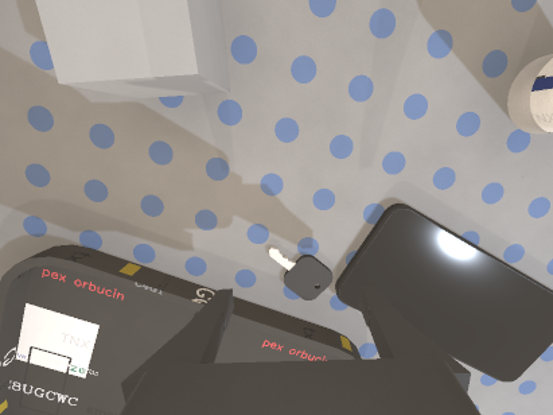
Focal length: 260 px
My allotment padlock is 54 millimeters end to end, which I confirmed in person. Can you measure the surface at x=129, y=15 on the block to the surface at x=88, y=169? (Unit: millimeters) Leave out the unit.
104
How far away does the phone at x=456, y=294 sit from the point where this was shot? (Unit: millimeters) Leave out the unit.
167
